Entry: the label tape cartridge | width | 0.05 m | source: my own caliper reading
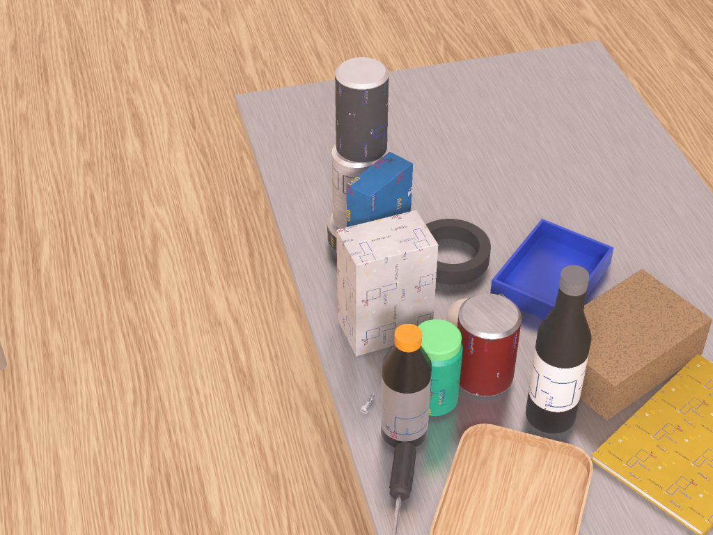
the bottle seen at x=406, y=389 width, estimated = 0.05 m
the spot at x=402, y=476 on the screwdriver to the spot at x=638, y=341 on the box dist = 0.33 m
